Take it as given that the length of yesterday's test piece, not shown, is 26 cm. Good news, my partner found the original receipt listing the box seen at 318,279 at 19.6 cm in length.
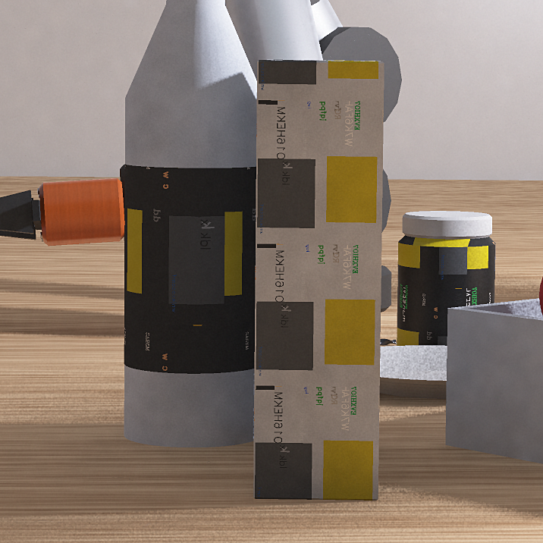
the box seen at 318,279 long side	19.6 cm
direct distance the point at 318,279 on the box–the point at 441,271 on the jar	42.8 cm
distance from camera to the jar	135.6 cm
